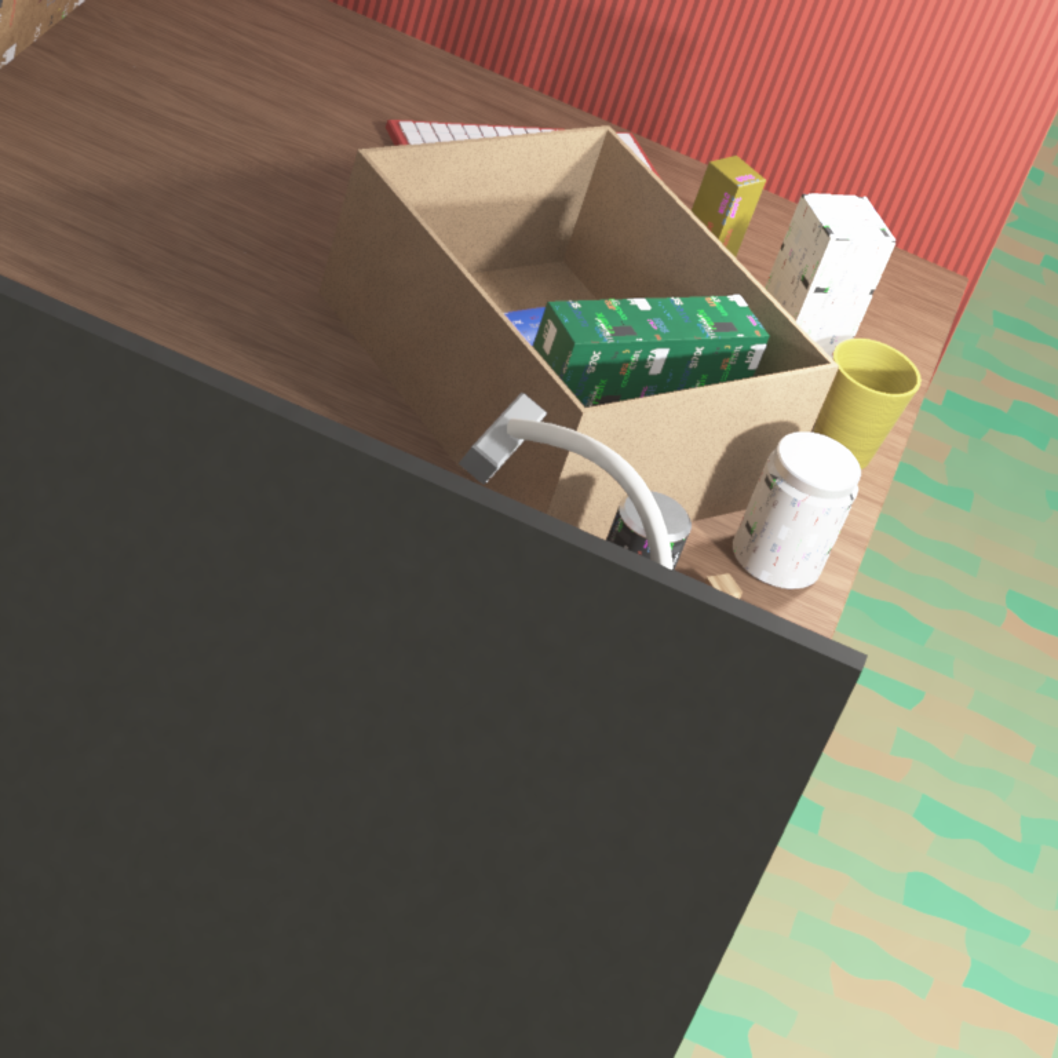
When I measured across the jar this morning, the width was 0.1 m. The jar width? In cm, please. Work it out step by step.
Real size = 10.0 cm (your figure)
No estimate is needed, so the answer is 10.0 cm.
